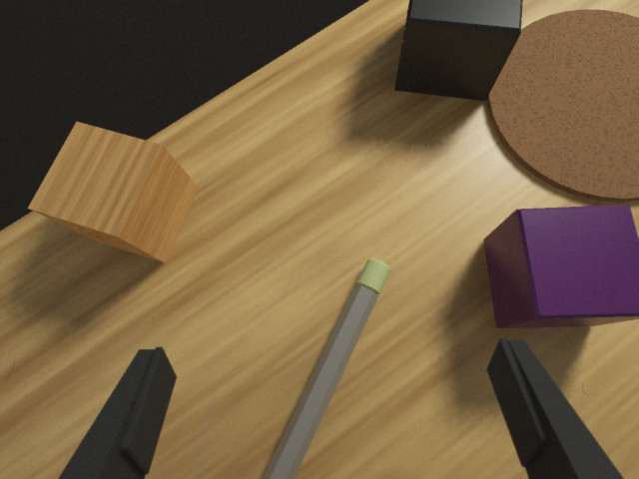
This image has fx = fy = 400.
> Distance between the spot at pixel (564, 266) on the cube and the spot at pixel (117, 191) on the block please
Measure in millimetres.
around 158 millimeters
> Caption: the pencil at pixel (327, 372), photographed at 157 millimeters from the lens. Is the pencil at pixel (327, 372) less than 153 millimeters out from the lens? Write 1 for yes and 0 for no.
0
